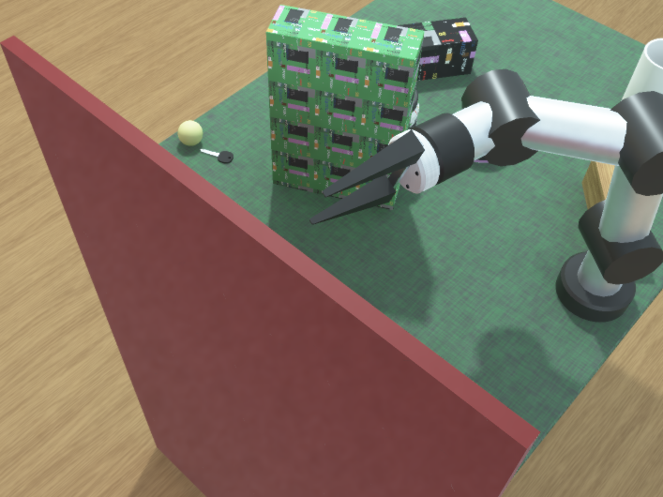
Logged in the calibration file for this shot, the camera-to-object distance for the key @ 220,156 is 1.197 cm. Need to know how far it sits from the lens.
I think there's been a mix-up: it looks like 1.197 m, not 1.197 cm.
